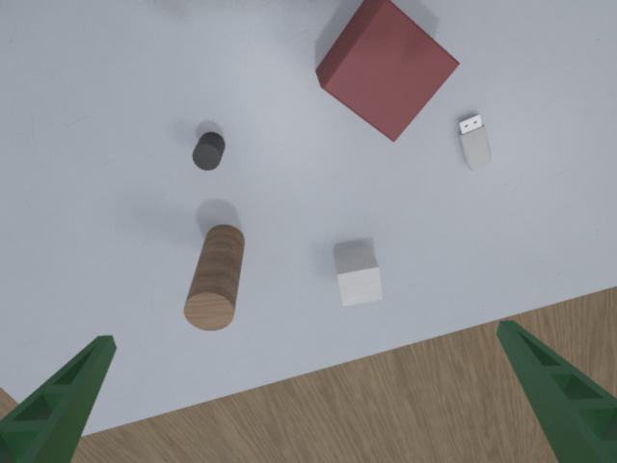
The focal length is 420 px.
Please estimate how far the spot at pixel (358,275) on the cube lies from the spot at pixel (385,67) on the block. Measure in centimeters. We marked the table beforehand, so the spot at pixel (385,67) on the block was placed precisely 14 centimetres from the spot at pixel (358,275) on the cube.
14 centimetres
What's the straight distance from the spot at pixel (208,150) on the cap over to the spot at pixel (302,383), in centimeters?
~111 centimetres
